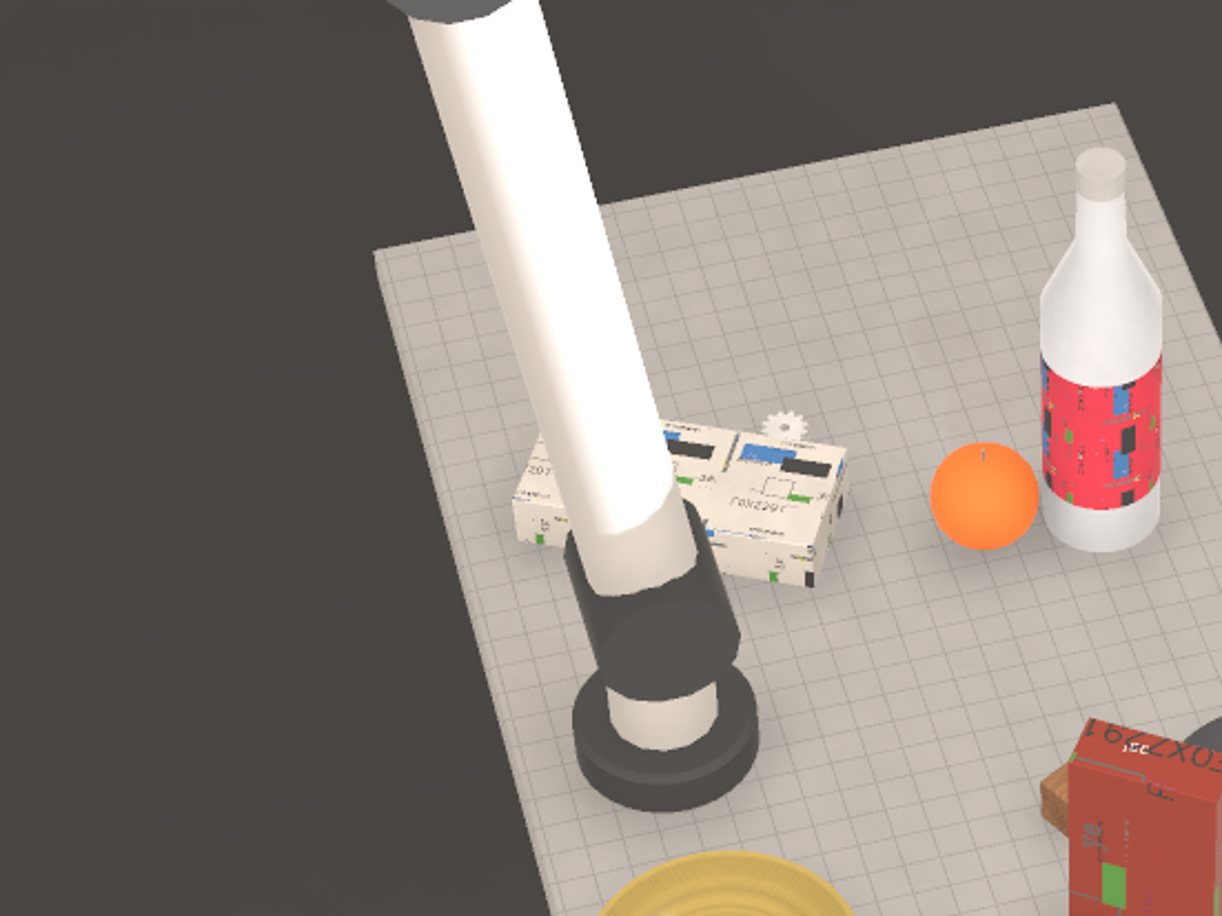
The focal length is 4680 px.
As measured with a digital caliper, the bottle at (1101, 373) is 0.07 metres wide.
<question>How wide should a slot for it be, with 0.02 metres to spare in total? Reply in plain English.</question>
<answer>That comes to 0.09 metres.</answer>
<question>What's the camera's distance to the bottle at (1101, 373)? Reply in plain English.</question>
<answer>Along the camera's viewing axis, the bottle at (1101, 373) is 2.73 metres out.</answer>
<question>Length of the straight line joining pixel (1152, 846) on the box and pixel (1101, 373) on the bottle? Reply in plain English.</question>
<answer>A straight line from pixel (1152, 846) on the box to pixel (1101, 373) on the bottle would be 0.32 metres long.</answer>
